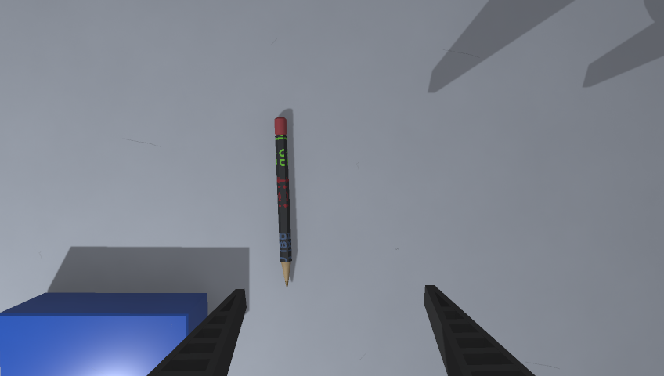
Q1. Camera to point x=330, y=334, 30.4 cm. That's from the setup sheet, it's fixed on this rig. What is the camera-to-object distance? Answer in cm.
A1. 30.4 cm

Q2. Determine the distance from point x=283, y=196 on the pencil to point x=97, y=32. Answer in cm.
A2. 17.5 cm

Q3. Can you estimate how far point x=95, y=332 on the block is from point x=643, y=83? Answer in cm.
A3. 41 cm

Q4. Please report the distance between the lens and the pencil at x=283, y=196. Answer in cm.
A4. 29.1 cm

